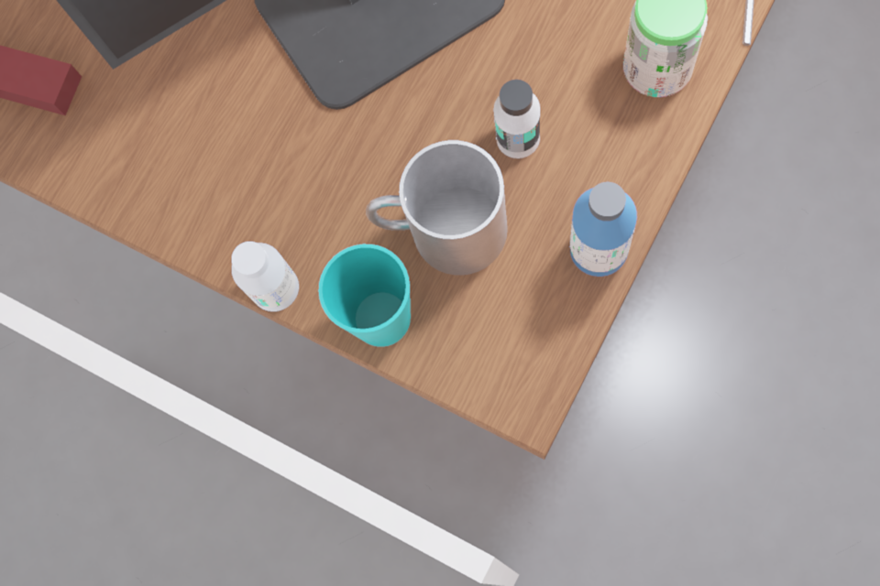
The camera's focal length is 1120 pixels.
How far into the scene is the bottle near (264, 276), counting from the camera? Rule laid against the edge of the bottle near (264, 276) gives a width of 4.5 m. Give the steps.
4.5 m can't be right, so I'll go by the picture.
True size ≈ 4.5 cm
Endpoints: (246, 293), (281, 257)
Size in the image = √((281 − 246)² + (293 − 257)²) = 50 px
Depth = focal length × true size / size in the image = 1120 × 4.5 / 50 = 100.8 cm
